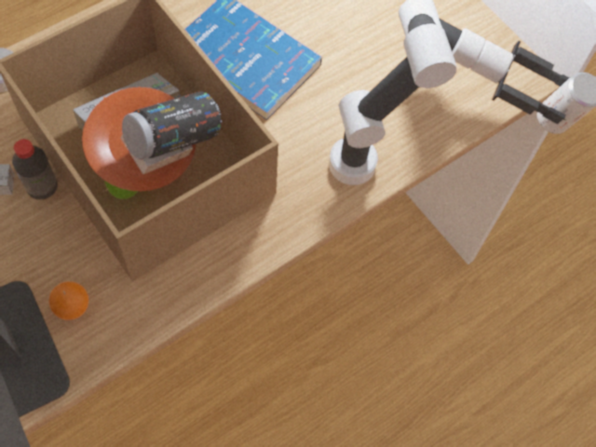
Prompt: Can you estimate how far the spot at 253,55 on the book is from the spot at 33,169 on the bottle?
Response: 0.48 m

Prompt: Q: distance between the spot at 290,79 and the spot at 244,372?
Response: 0.96 m

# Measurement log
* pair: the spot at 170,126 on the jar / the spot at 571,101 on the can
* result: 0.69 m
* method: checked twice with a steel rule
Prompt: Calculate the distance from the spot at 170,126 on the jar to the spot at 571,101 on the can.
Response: 0.69 m

